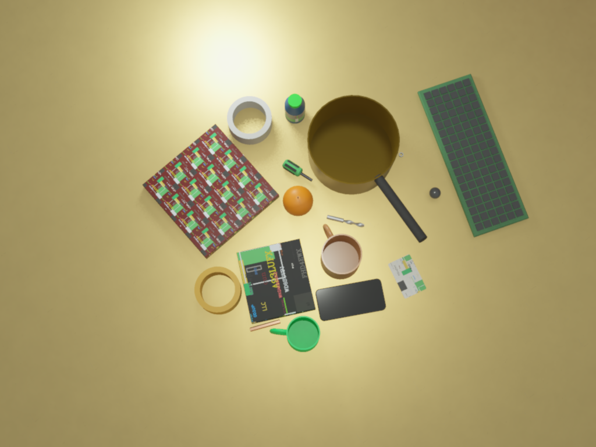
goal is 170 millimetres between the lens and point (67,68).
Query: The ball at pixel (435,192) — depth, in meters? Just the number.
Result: 2.18
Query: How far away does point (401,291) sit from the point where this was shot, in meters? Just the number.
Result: 2.16
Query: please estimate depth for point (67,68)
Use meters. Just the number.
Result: 2.26
